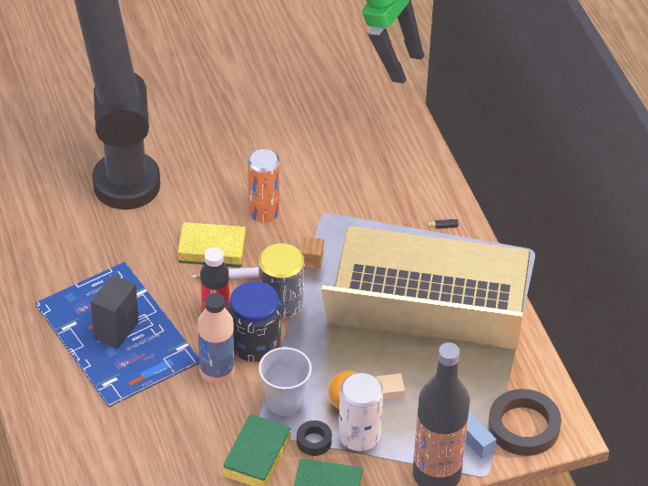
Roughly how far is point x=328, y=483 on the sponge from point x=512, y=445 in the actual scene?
30 centimeters
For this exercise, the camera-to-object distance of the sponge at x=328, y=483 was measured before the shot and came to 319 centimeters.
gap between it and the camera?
319 centimeters
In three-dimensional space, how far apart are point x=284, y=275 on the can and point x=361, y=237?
24 centimeters
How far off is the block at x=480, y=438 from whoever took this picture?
324 centimeters
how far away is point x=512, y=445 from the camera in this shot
325 centimeters
